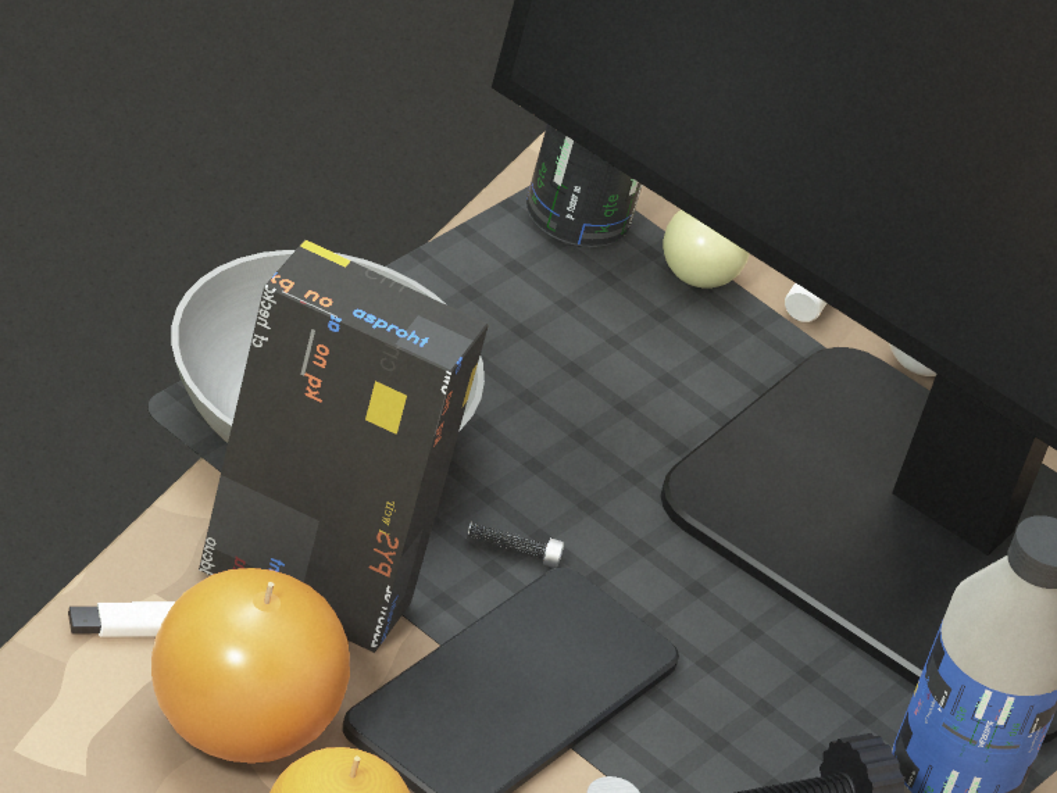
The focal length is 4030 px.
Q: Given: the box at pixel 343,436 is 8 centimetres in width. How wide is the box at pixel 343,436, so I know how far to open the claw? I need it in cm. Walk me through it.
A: Actual size = 8.0 cm (as stated)
Answer: 8.0 cm
